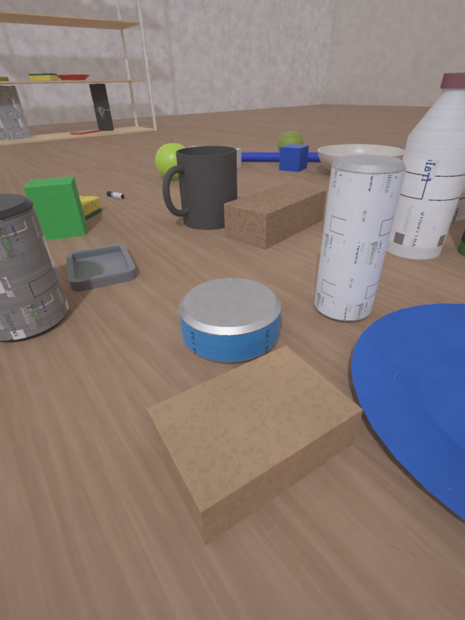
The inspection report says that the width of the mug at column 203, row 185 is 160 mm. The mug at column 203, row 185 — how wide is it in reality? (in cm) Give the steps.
Physical size = 16.0 cm (given)
Answer: 16.0 cm
